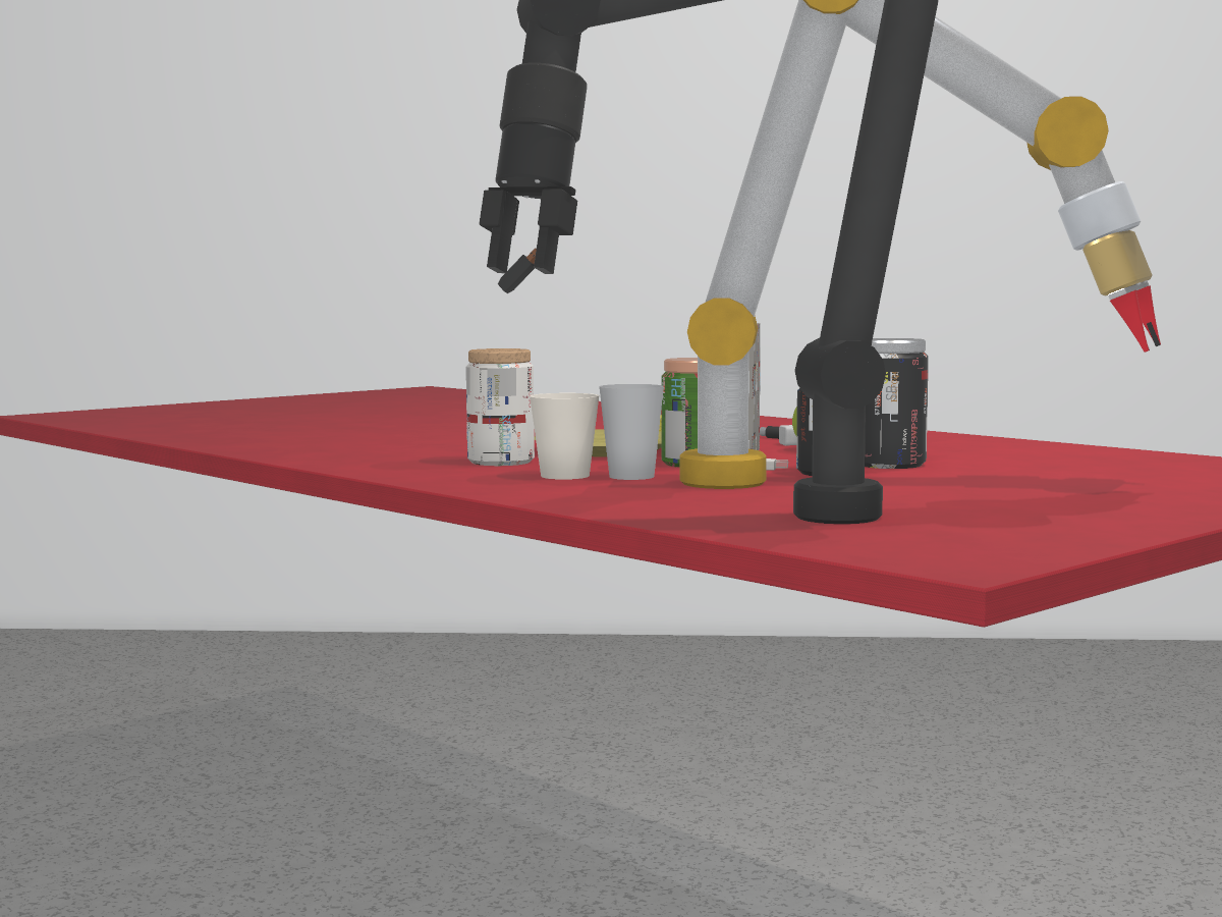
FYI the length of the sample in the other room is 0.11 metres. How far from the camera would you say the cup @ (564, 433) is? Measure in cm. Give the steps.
True size: about 9.8 cm
Endpoints: (564, 393), (564, 478)
Size in the image = 478 - 393 = 85 px
Focal length: about 1550 px
Depth = focal length * true size / size in the image = 1550 * 9.8 / 85 = 178.7 cm
